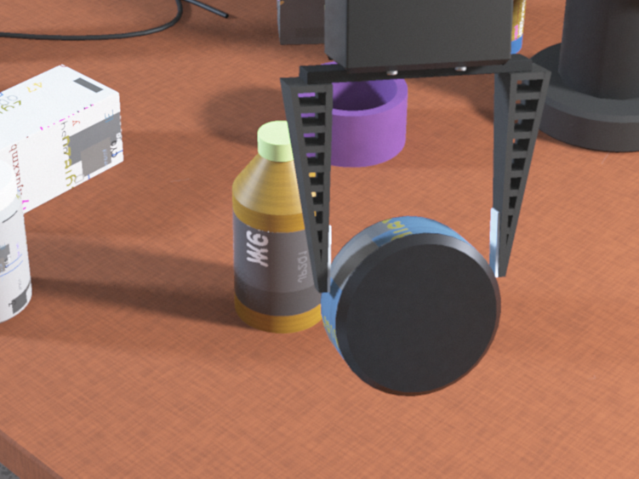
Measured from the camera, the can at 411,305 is 69.8 cm away.
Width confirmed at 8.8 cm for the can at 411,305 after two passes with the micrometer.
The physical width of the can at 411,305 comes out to 8.8 cm.
